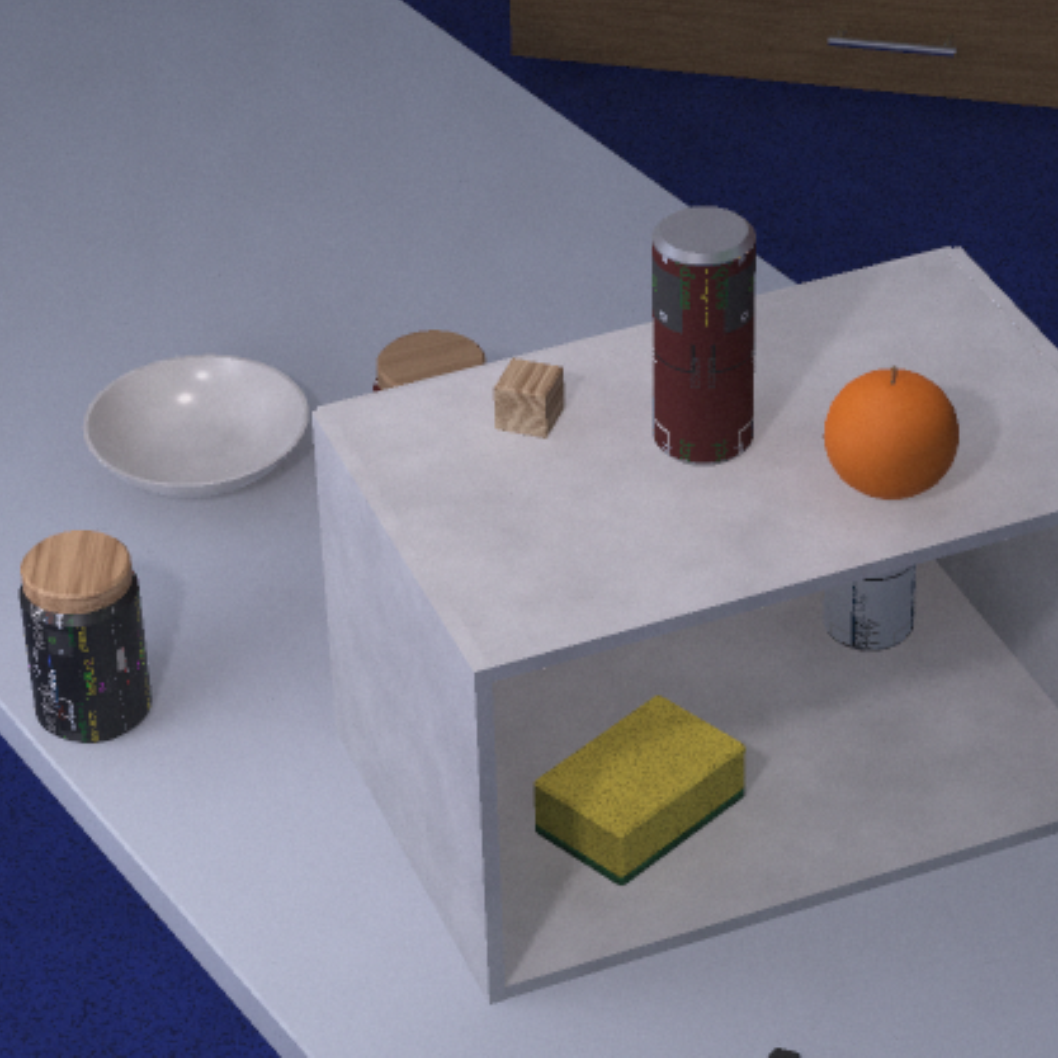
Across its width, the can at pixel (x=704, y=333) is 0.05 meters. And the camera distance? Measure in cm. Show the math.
Physical span ≈ 5.0 cm (from the question)
Edges: (653, 336), (752, 336)
Span in pixels = 752 − 653 = 99 px
Focal length ≈ 3590 px
Depth = focal length × physical span / span in pixels = 3590 × 5.0 / 99 = 181.3 cm
